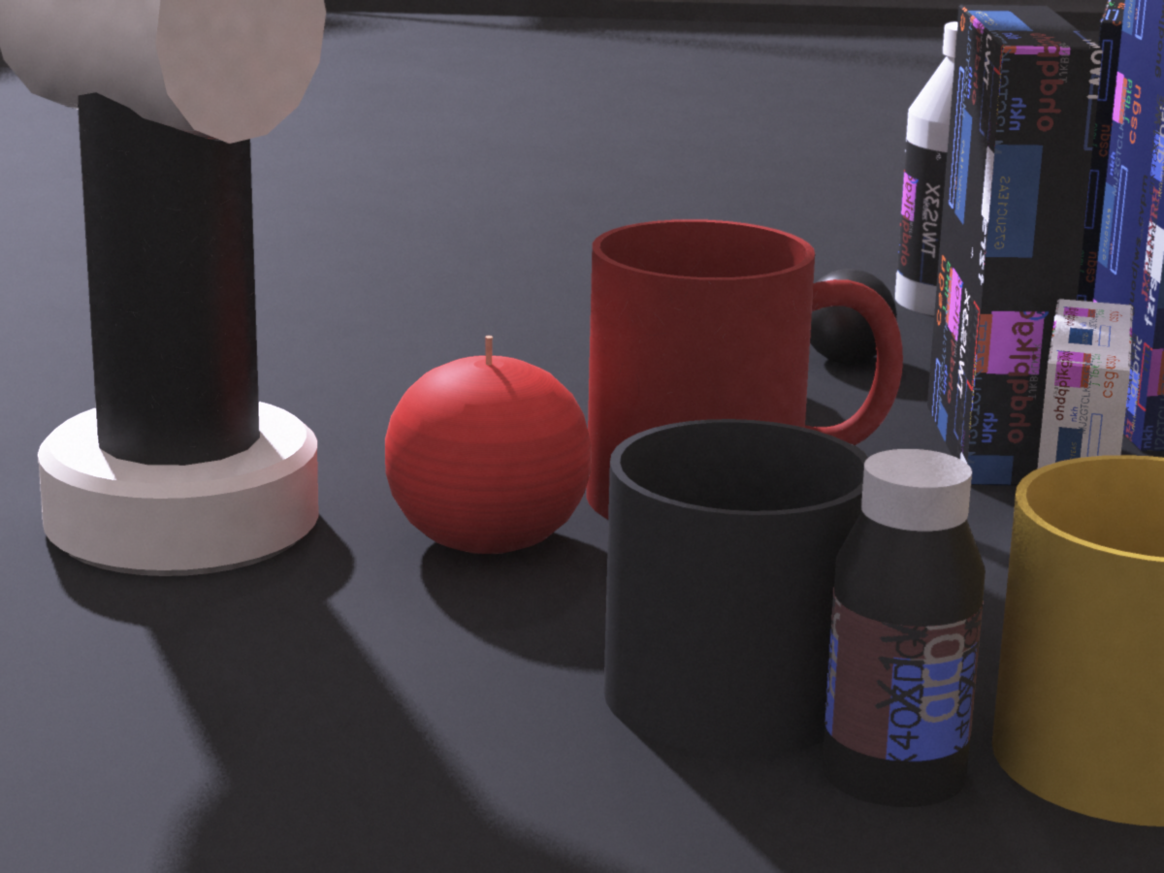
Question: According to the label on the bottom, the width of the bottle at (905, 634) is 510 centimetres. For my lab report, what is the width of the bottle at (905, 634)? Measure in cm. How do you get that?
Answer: 510 centimetres can't be right, so I'll go by the picture.
Distance from the camera ≈ 63.4 cm
Endpoints: (832, 621), (978, 633)
Size in the image = sqrt((978 - 832)^2 + (633 - 621)^2) = 146 px
Focal length ≈ 2230 px
True size = distance from the camera * size in the image / focal length = 63.4 * 146 / 2230 = 4.2 cm
